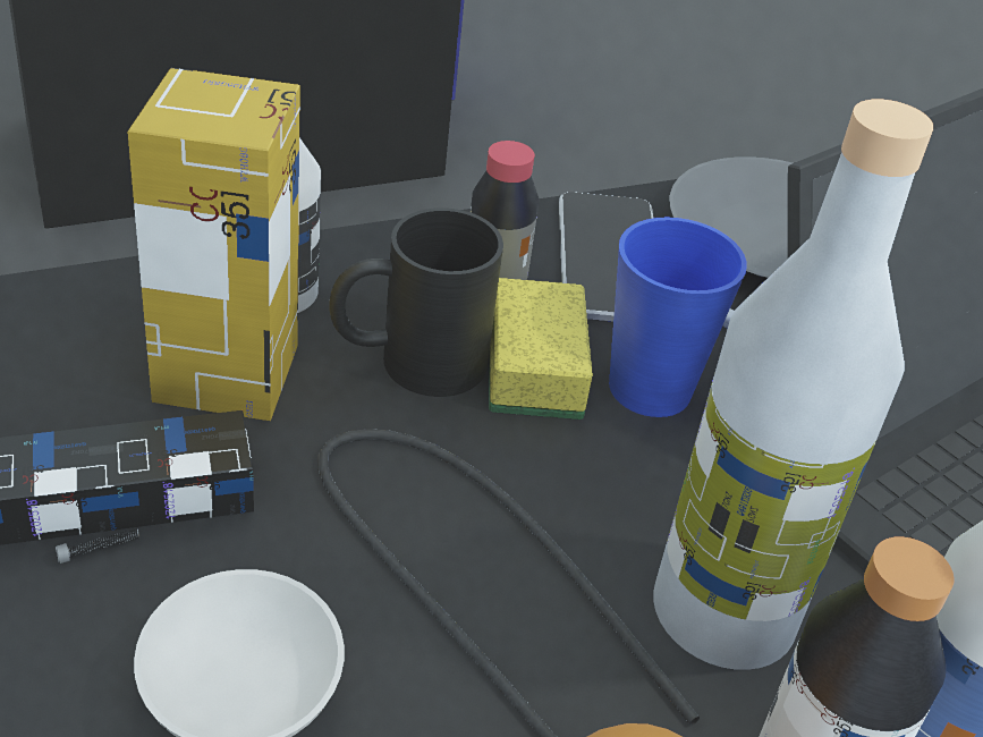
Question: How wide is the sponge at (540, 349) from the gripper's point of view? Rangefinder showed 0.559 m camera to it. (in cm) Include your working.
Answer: Distance ≈ 55.9 cm (given)
Edges: (490, 344), (589, 352)
Apparent size = √((589 - 490)² + (352 - 344)²) = 99 px
Focal length ≈ 1230 px
Physical size = distance × apparent size / focal length = 55.9 × 99 / 1230 = 4.5 cm
